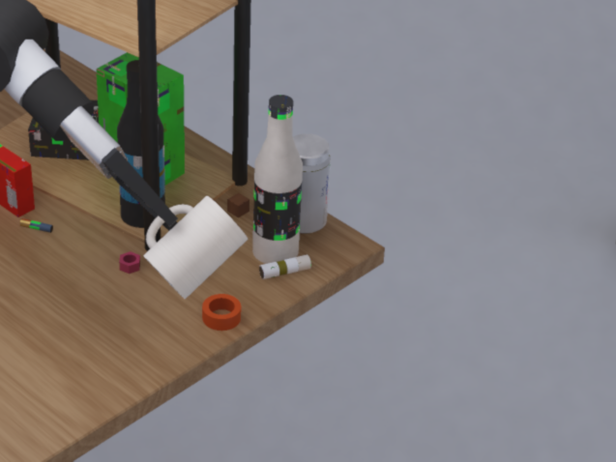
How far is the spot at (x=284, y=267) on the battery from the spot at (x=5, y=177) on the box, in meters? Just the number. 0.39
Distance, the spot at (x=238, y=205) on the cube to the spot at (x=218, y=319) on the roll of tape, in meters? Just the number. 0.23
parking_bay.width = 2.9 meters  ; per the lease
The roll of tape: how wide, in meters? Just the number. 0.05
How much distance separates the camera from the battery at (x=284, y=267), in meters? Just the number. 1.89
